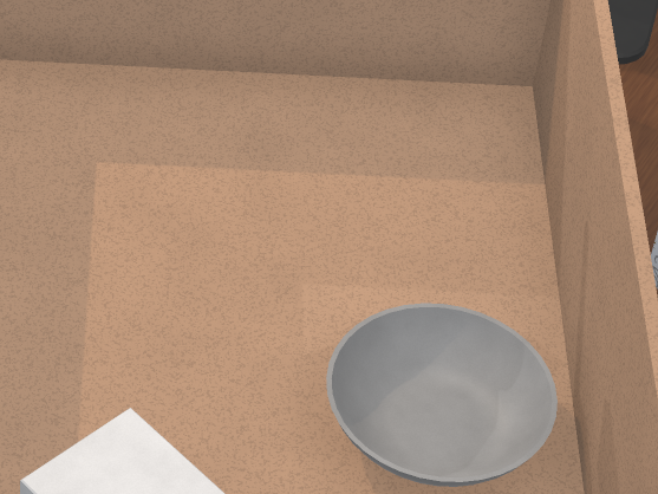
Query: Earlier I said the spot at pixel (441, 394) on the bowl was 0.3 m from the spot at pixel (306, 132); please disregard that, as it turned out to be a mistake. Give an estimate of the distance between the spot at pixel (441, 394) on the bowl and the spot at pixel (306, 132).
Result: 0.23 m.
